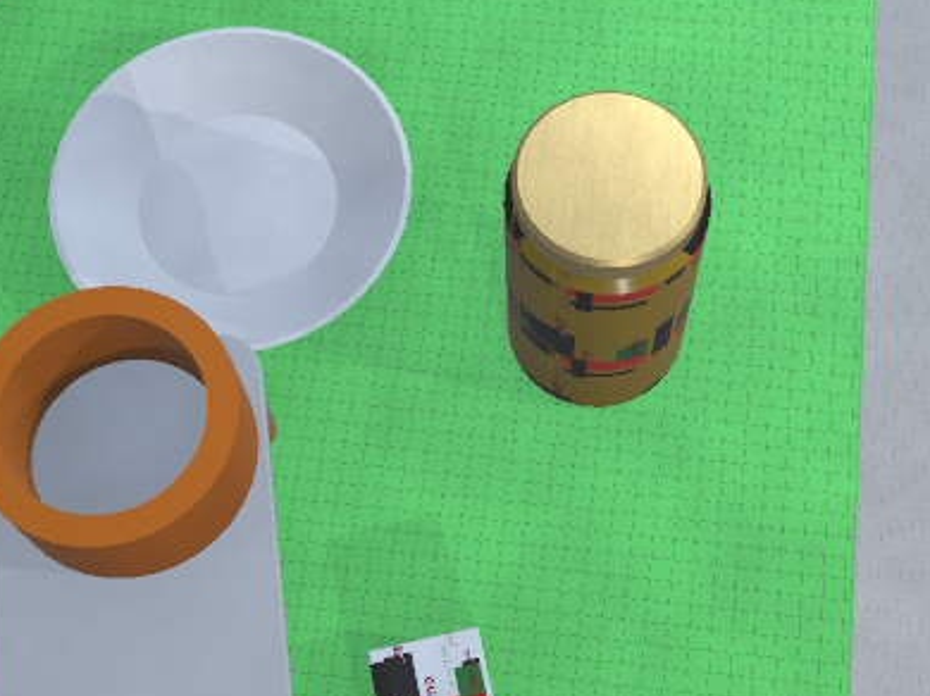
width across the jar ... 7.1 centimetres
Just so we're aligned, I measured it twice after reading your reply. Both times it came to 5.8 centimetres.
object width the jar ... 5.8 centimetres
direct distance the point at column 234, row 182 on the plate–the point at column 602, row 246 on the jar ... 19.4 centimetres
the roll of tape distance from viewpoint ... 53.9 centimetres
